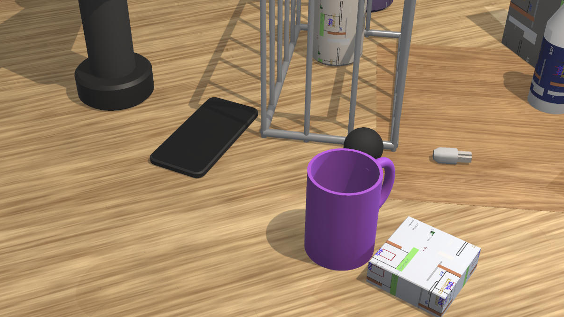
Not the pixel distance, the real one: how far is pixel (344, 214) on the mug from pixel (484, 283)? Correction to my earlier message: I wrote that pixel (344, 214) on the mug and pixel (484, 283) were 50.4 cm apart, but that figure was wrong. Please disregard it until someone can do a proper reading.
Approximately 14.7 cm.
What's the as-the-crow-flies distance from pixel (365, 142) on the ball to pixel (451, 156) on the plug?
Approximately 10 cm.
